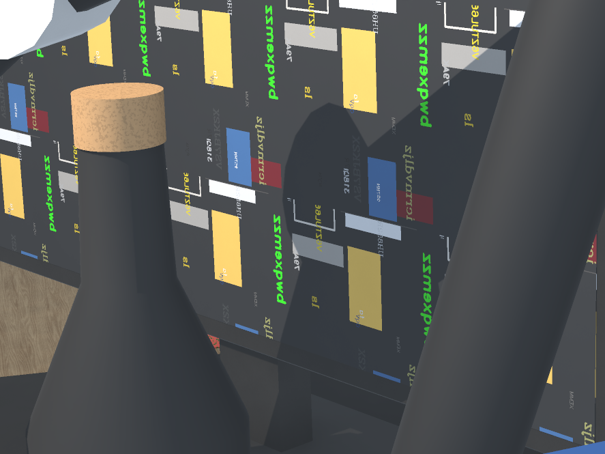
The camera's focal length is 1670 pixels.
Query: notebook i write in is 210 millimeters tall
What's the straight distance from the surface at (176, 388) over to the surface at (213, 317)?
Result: My estimate is 462 millimeters.
